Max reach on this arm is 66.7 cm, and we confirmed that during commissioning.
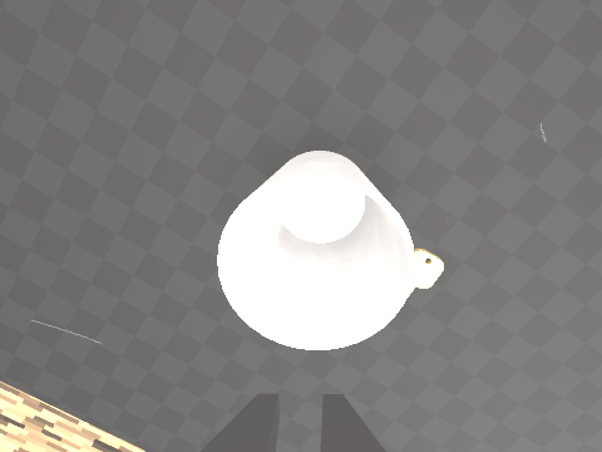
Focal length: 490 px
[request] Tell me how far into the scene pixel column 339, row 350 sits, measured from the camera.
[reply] It's 32.6 cm away.
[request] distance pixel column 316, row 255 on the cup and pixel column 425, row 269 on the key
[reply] Approximately 6.9 cm.
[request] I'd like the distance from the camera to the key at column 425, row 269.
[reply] 29.6 cm.
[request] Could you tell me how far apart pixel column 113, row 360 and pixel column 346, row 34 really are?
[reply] Around 25.7 cm, point to point.
